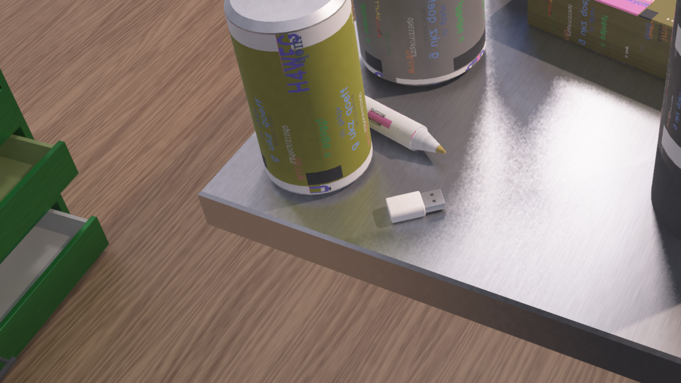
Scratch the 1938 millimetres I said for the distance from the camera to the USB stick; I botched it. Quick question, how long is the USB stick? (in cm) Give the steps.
Distance ≈ 52.6 cm
Endpoints: (388, 210), (443, 198)
Apparent span = √((443 − 388)² + (210 − 198)²) = 56 px
Focal length ≈ 940 px
Physical span = distance × apparent span / focal length = 52.6 × 56 / 940 = 3.1 cm
